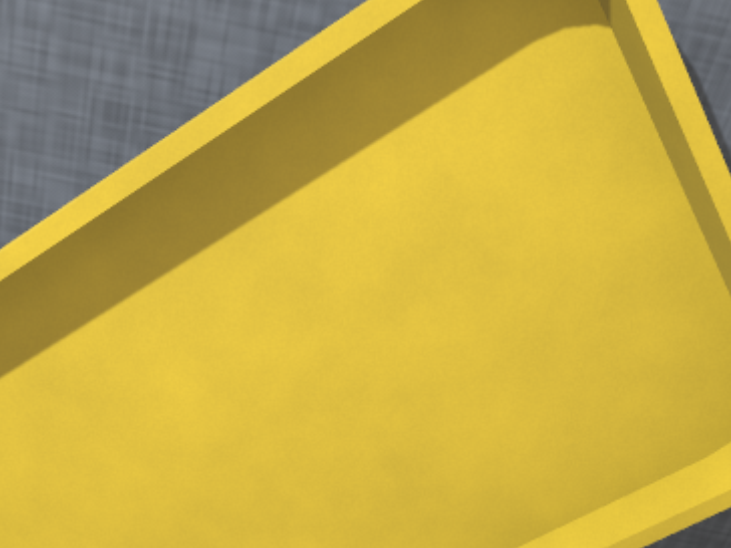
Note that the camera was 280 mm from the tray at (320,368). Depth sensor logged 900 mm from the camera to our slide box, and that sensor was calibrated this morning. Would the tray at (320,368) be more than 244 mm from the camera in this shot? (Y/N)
Y
